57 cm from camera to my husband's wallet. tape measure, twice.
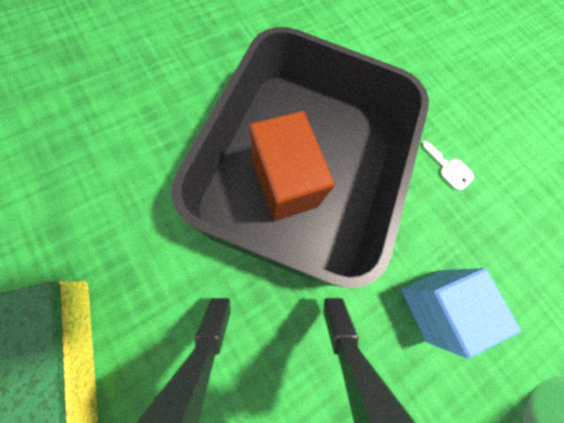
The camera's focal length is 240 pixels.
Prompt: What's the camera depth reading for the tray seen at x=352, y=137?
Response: The camera is 18 cm from the tray seen at x=352, y=137.

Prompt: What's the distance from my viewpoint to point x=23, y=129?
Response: It's roughly 16.5 cm from the lens.

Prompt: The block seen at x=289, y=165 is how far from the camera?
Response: About 12.3 cm from the camera.

